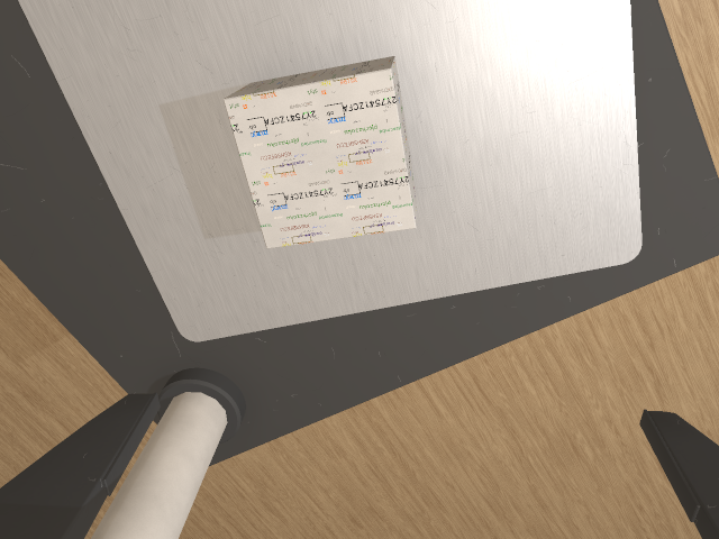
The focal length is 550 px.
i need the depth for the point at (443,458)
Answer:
1.818 m
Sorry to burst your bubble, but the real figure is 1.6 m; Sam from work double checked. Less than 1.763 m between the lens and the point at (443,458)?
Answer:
yes
